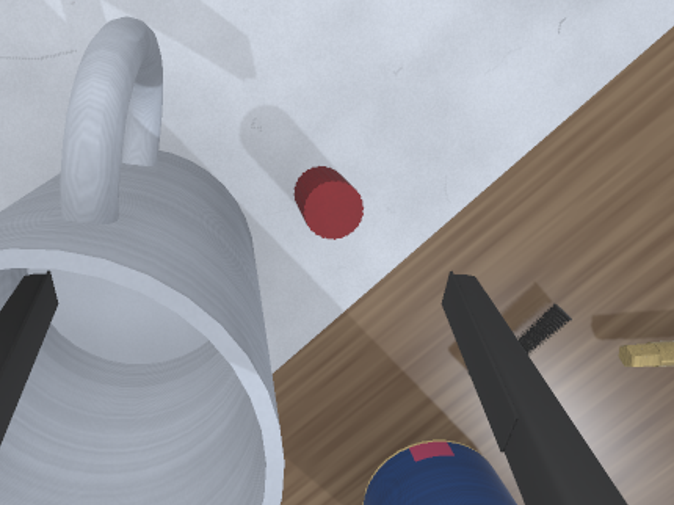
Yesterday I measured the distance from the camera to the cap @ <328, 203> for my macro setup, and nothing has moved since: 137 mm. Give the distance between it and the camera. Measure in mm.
137 mm.

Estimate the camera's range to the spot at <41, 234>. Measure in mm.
69 mm.

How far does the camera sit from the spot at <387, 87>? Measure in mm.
151 mm.

